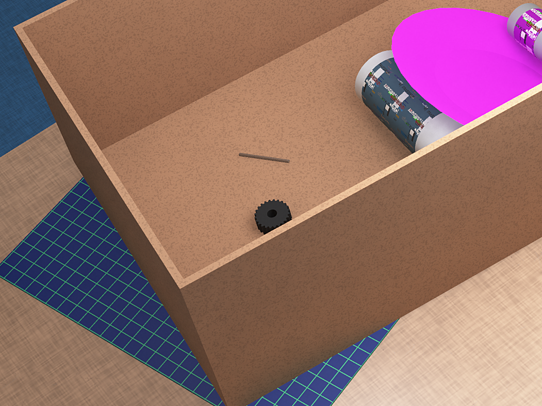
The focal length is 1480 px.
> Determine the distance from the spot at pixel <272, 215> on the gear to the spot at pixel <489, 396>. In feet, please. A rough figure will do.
1
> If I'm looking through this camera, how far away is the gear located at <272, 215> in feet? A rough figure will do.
5
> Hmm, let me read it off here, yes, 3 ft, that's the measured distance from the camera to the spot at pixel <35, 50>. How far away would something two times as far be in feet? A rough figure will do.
6
